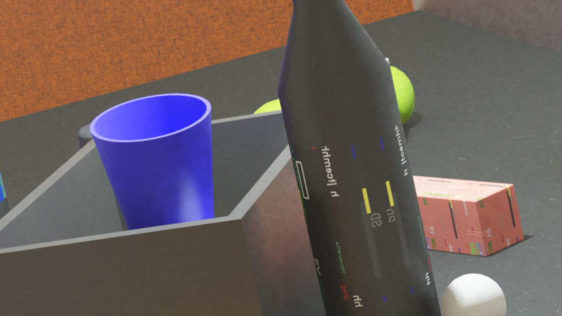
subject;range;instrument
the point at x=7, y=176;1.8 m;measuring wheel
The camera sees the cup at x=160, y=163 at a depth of 1.25 m.
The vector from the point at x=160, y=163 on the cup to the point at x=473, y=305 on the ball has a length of 0.19 m.
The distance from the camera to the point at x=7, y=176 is 1.8 m.
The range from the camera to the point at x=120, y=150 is 1.25 m.
